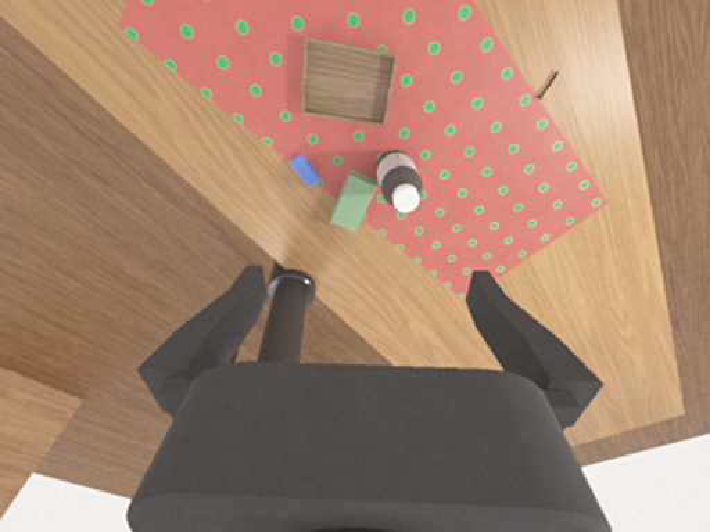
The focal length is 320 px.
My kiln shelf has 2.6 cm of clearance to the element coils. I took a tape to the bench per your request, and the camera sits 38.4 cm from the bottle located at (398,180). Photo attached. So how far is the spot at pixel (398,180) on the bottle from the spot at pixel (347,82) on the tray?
14 cm

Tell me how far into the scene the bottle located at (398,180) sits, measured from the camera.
38.4 cm

